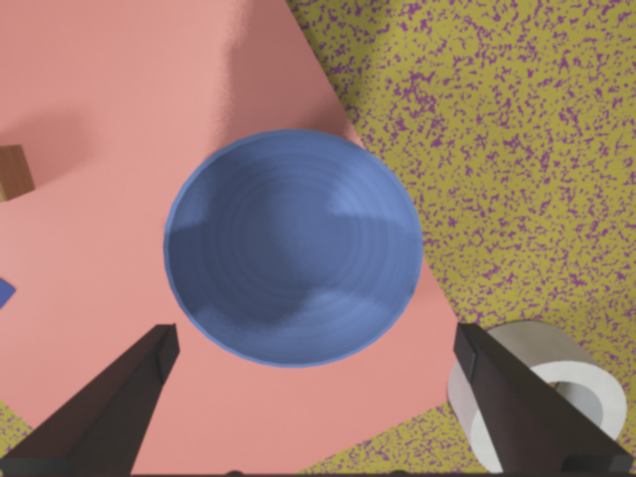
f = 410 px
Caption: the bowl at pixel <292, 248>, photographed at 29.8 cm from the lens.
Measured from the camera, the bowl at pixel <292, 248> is 29.8 cm away.
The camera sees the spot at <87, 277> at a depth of 30.5 cm.
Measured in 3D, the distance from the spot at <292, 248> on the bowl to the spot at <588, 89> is 22.5 cm.
